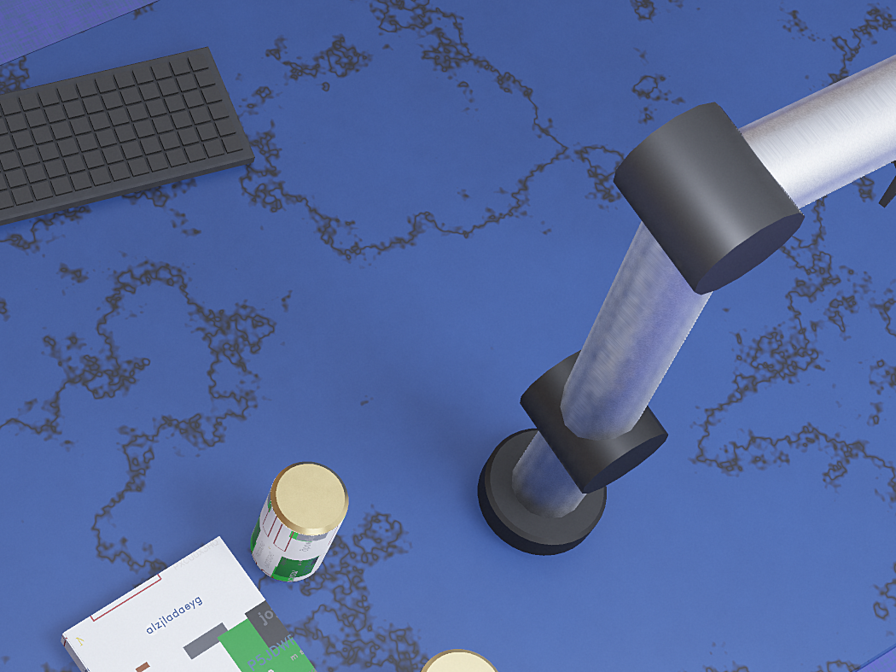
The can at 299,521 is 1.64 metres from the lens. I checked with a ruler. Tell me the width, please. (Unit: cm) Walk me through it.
Distance from the camera = 164.0 cm (given)
Endpoints: (264, 504), (333, 539)
Size in pixels = √((333 − 264)² + (539 − 504)²) = 77 px
Focal length ≈ 2160 px
Actual size = distance from the camera × size in pixels / focal length = 164.0 × 77 / 2160 = 5.8 cm
